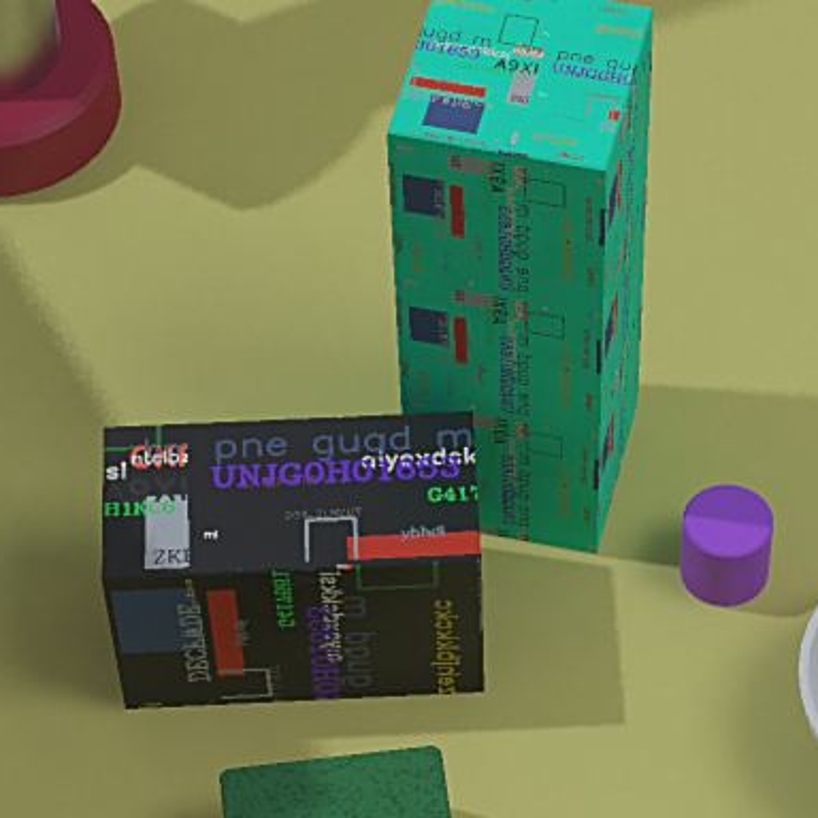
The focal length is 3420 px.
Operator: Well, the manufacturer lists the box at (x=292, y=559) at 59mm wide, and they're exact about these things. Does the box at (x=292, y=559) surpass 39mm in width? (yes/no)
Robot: yes
